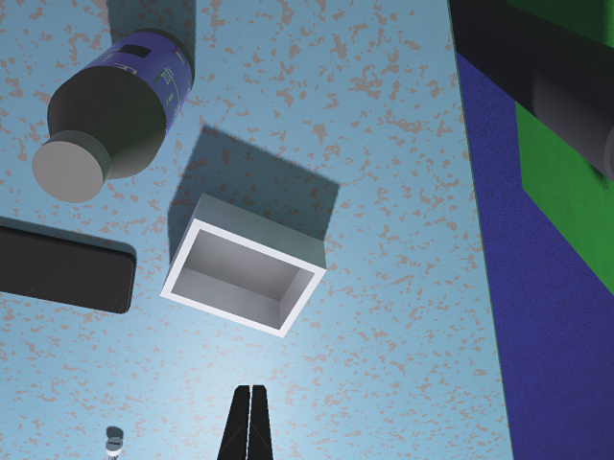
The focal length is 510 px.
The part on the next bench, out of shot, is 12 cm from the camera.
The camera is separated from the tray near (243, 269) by 46.3 cm.
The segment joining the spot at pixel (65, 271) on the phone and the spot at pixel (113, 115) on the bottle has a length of 25.9 cm.
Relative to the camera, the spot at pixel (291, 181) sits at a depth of 42 cm.
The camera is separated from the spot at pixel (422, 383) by 55.7 cm.
